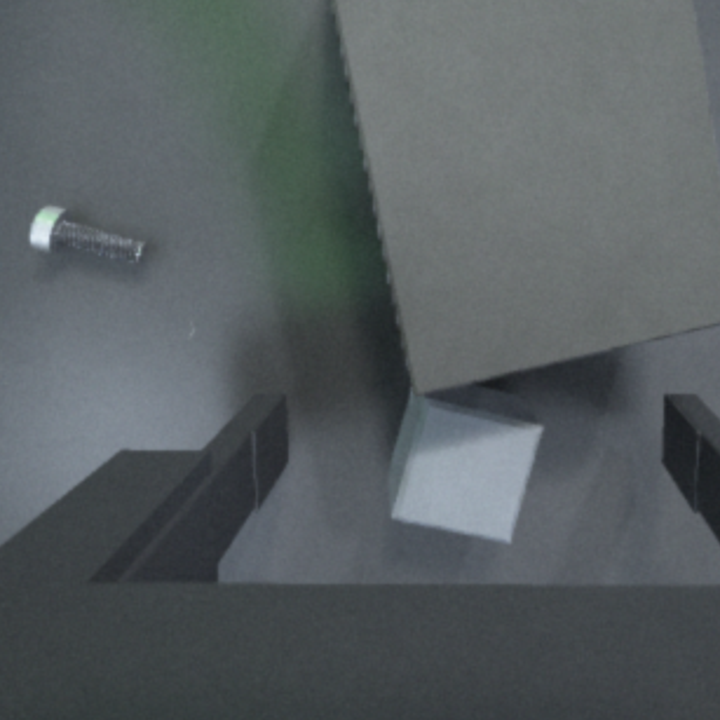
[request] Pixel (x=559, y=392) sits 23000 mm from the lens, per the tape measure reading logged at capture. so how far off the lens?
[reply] I think there's been a mix-up: it looks like 186 mm, not 23000 mm.
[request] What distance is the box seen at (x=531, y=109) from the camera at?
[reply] 120 mm, roughly.
